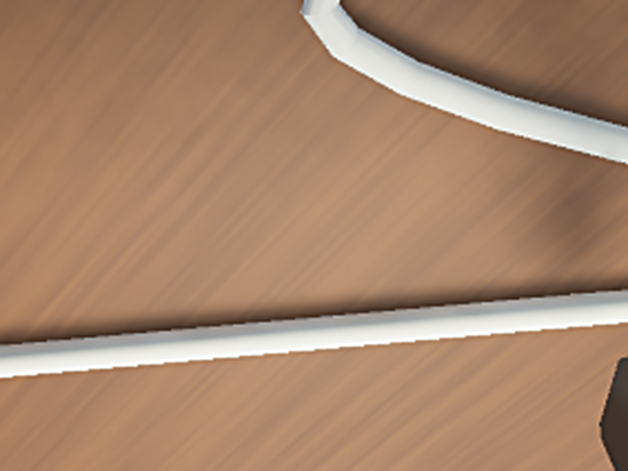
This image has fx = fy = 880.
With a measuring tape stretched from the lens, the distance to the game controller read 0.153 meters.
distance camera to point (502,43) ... 0.098 meters
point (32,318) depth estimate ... 0.113 meters
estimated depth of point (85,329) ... 0.114 meters
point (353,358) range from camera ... 0.121 meters
